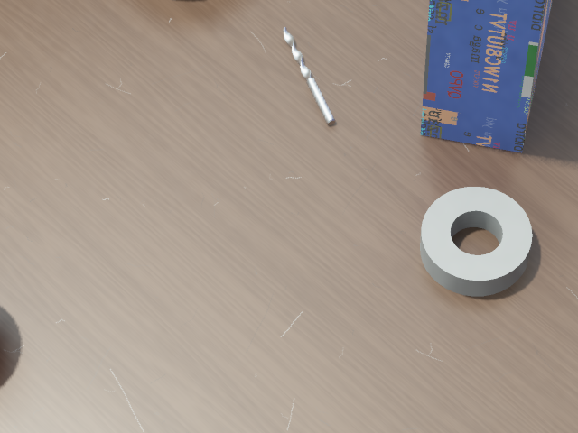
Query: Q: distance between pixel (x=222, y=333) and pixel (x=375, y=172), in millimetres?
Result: approximately 149 mm
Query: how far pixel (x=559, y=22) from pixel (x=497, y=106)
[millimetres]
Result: approximately 122 mm
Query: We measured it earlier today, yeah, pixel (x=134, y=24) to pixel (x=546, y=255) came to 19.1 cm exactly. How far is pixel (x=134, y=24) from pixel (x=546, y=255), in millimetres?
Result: 191 mm
